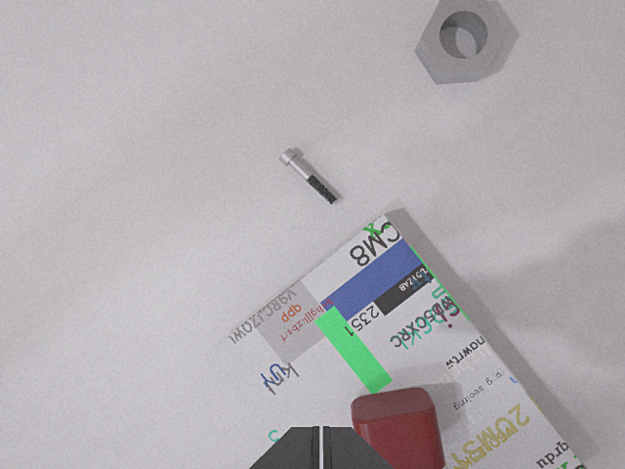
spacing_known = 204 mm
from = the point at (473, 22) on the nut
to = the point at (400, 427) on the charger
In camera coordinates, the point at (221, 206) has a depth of 267 mm.
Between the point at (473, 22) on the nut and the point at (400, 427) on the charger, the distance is 204 mm.
